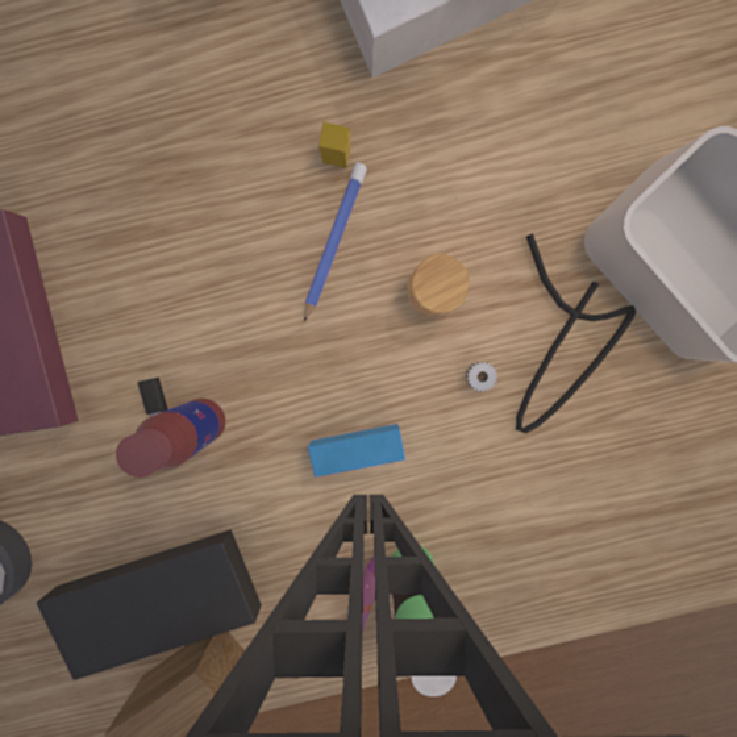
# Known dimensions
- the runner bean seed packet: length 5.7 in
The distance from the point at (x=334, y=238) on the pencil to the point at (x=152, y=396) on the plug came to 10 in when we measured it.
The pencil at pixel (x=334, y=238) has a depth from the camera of 13.4 in.
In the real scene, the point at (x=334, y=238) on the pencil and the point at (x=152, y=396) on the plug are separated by 10 in, point to point.
